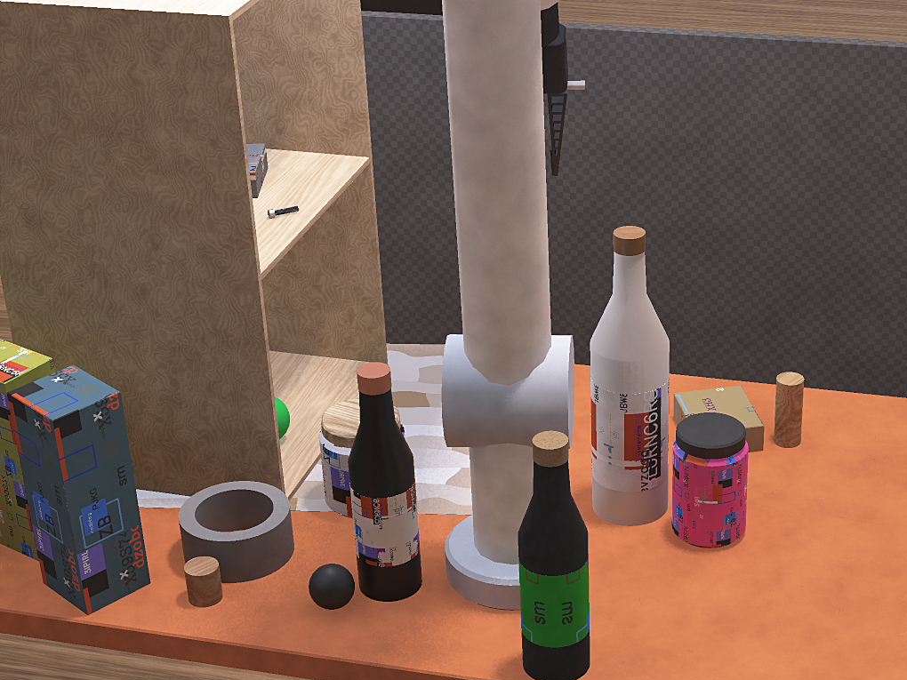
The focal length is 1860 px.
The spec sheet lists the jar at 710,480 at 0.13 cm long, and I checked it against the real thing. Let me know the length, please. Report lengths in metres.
Roughly 0.13 meters. The 0.13 cm figure must have the wrong number or unit.

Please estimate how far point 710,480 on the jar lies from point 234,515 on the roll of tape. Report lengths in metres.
About 0.47 meters apart.

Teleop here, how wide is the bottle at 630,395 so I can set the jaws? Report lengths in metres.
It's about 0.07 meters across.

